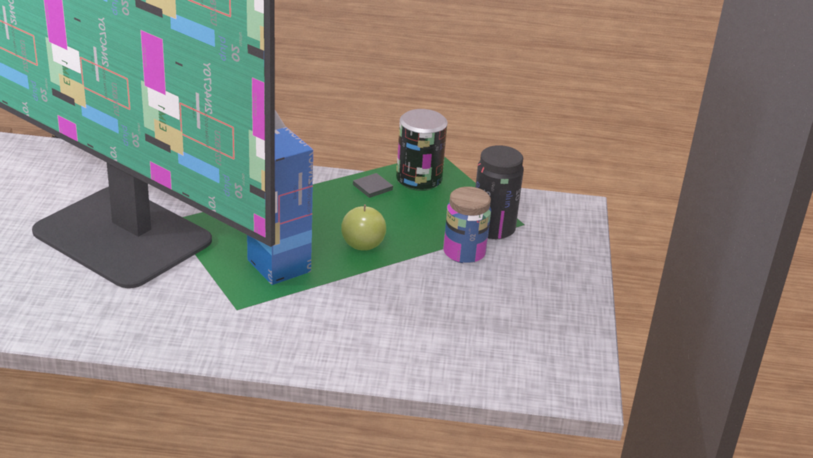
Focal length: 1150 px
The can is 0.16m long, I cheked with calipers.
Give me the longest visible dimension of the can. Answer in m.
0.16m
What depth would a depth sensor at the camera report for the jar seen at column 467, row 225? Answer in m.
roughly 2.04m
